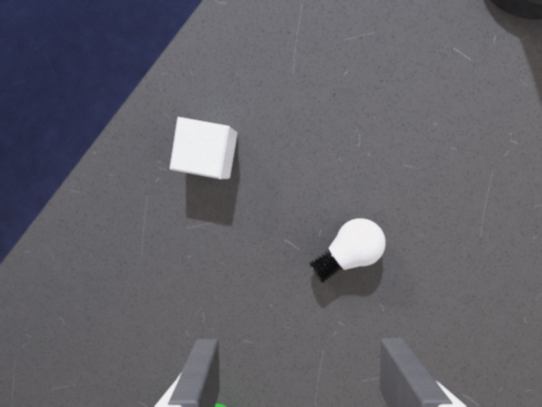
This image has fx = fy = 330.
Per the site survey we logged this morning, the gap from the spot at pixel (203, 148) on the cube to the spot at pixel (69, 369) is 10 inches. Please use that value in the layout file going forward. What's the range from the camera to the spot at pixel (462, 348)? 11 inches
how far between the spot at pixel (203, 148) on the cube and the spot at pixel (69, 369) 10 inches
